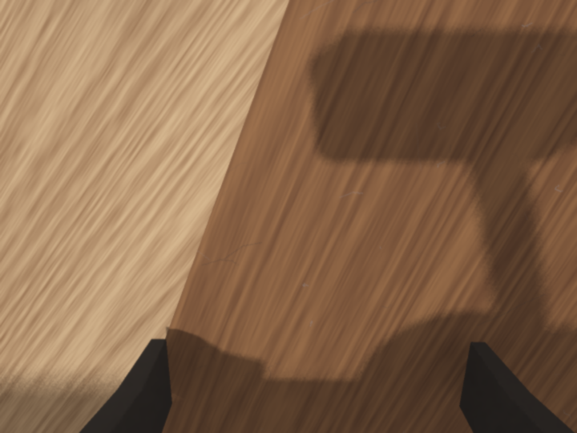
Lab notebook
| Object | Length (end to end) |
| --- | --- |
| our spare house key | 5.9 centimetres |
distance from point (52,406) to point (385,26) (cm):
15.5
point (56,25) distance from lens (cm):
10.3
